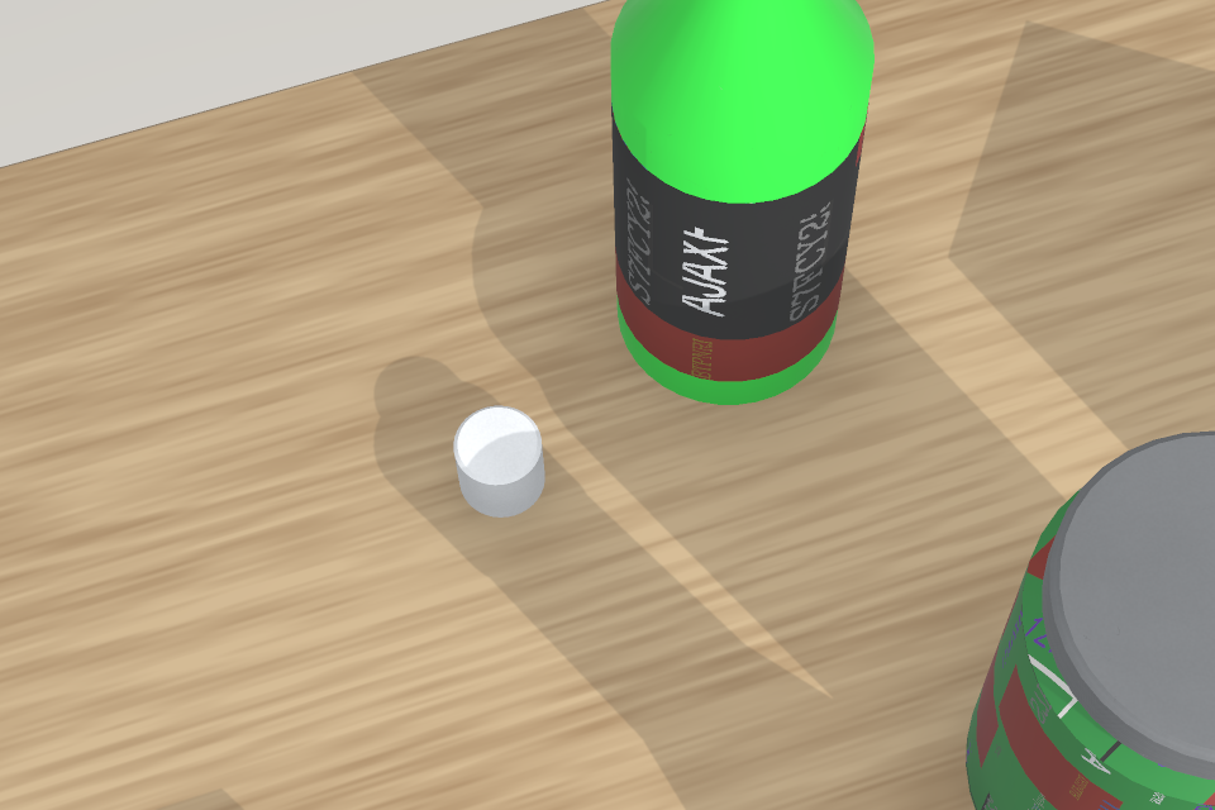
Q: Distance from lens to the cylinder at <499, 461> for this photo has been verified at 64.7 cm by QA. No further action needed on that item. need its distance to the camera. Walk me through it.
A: Depth = 64.7 cm (from the question)
There's nothing to calculate: the depth is 64.7 cm.
